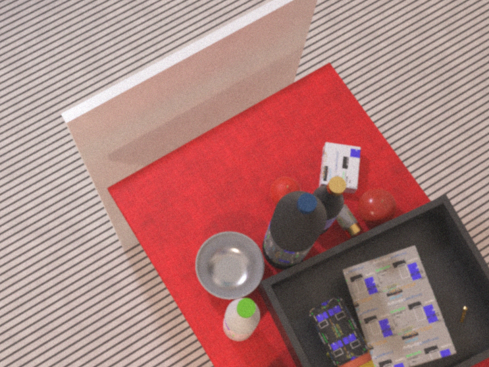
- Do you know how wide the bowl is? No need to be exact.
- around 0.13m
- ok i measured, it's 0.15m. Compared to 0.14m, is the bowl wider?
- yes
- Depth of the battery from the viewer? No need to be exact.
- around 1.58m
